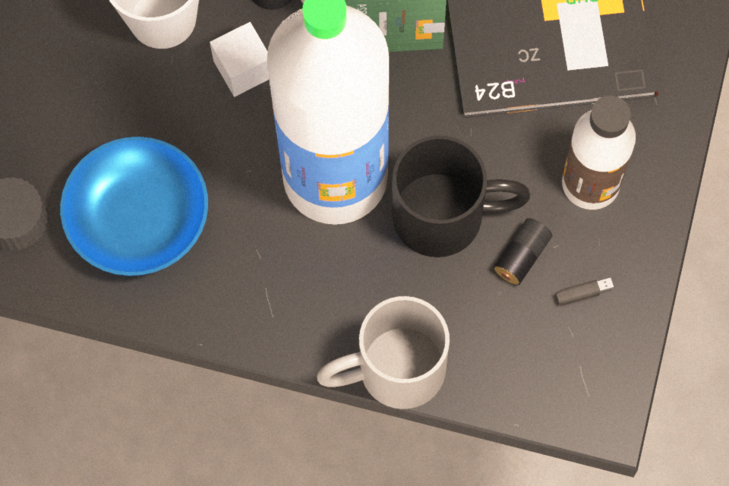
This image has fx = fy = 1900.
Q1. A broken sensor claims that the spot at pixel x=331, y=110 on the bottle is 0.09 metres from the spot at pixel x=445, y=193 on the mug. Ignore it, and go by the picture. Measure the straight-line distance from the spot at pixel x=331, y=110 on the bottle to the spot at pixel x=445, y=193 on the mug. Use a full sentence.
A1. The Euclidean distance from the spot at pixel x=331, y=110 on the bottle to the spot at pixel x=445, y=193 on the mug measures 0.25 metres.

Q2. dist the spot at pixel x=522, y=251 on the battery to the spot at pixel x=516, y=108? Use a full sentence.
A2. Measured point to point, the spot at pixel x=522, y=251 on the battery and the spot at pixel x=516, y=108 are 0.14 metres apart.

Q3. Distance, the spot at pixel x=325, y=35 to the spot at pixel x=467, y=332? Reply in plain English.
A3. Straight-line distance, the spot at pixel x=325, y=35 to the spot at pixel x=467, y=332: 0.34 metres.

